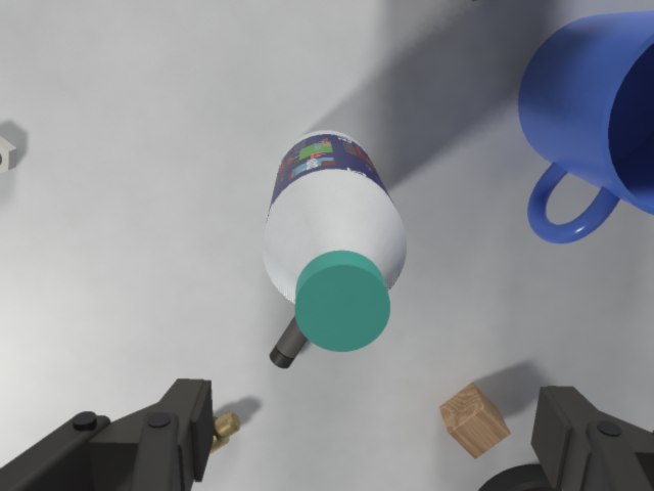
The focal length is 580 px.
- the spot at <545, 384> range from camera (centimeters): 40.5
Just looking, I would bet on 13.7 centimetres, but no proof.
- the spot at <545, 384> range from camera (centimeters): 40.5
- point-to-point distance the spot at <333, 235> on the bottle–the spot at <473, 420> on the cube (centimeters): 23.1
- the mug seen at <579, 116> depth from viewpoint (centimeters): 26.3
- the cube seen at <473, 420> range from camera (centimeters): 37.8
